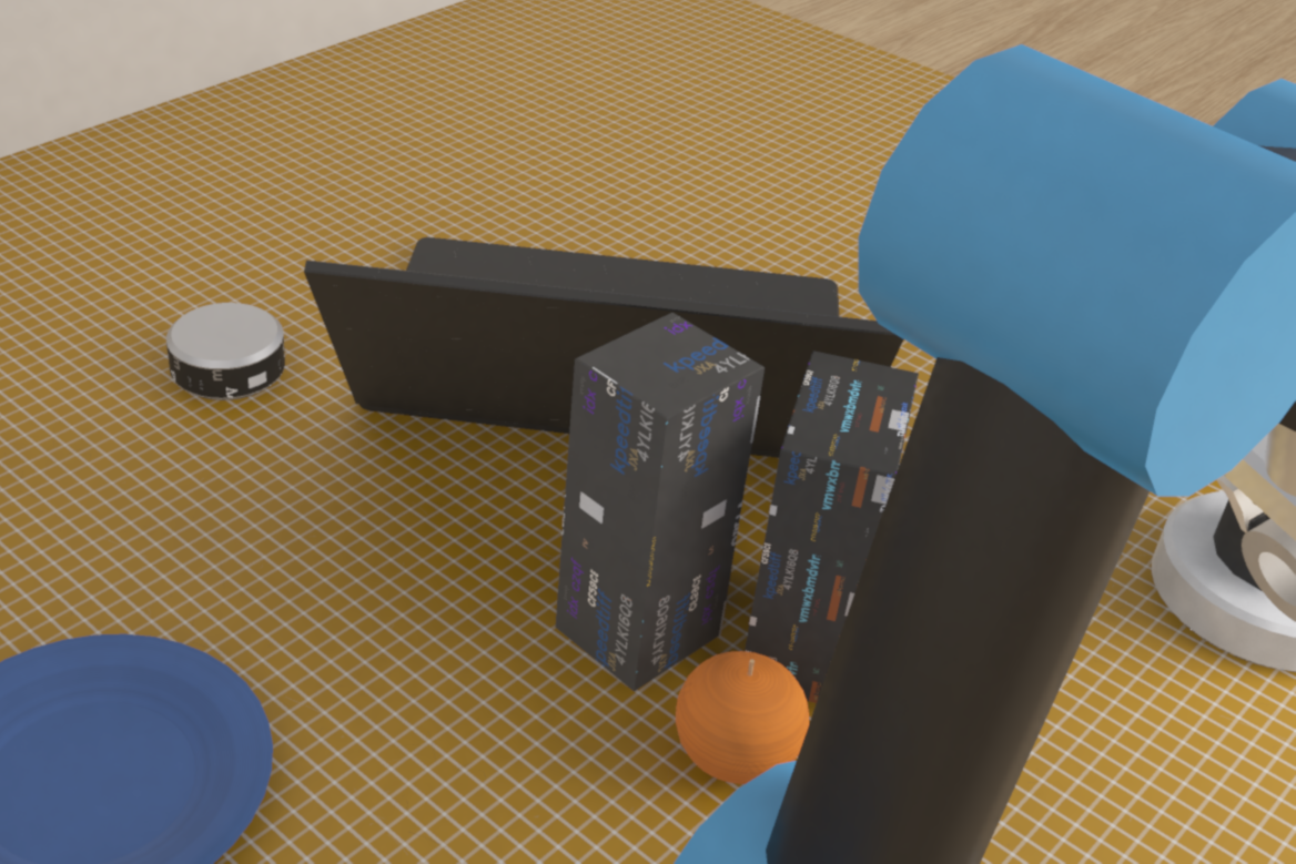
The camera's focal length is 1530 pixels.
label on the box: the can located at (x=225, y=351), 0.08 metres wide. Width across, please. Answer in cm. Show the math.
Real span = 8.0 cm, as given
Answer: 8.0 cm
